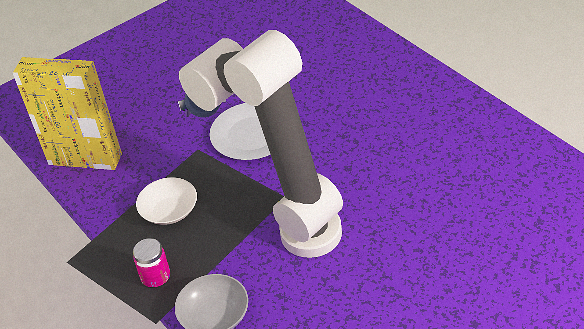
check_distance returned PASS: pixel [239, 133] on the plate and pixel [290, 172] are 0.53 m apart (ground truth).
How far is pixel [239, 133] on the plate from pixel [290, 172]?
The answer is 0.53 m.

